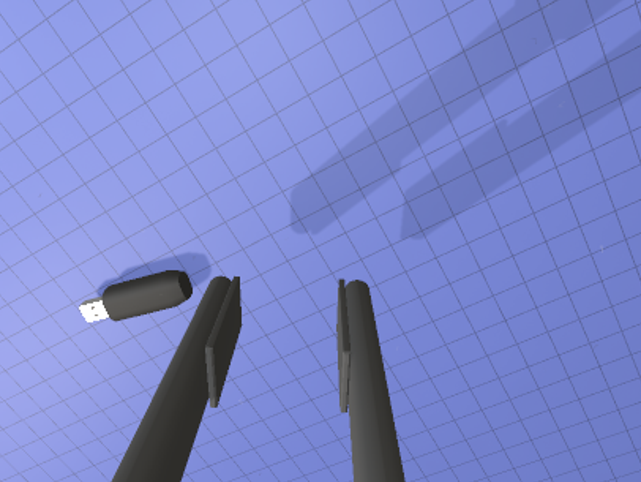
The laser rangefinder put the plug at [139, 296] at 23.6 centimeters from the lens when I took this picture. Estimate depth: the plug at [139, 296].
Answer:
23.6 centimeters
